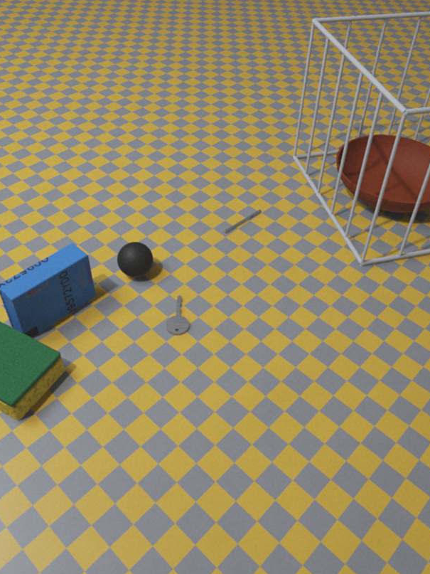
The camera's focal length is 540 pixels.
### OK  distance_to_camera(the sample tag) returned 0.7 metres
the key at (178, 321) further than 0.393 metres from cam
yes

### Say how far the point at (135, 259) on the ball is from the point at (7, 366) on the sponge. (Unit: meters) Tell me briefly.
Roughly 0.182 metres in a straight line.

